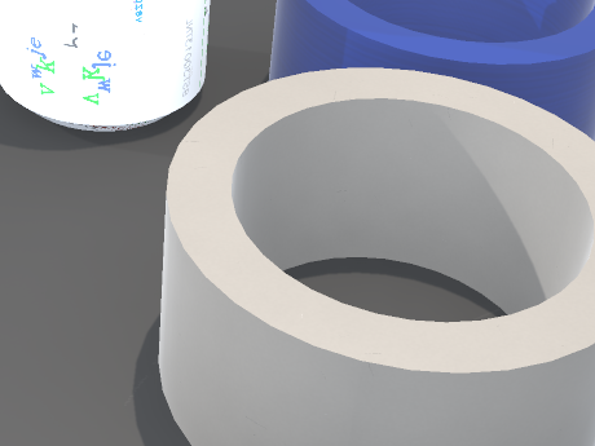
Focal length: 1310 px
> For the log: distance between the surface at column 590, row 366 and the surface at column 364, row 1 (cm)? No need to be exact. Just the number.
18
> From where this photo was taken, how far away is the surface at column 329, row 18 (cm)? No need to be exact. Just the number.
33
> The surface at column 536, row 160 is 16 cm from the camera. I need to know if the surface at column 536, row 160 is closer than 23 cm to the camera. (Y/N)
Y.
